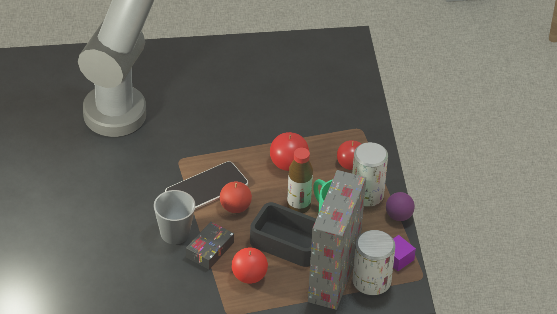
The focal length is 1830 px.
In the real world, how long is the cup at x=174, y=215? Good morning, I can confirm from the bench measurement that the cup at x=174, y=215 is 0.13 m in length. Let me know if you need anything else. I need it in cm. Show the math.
Physical size = 13.0 cm (as stated)
Answer: 13.0 cm
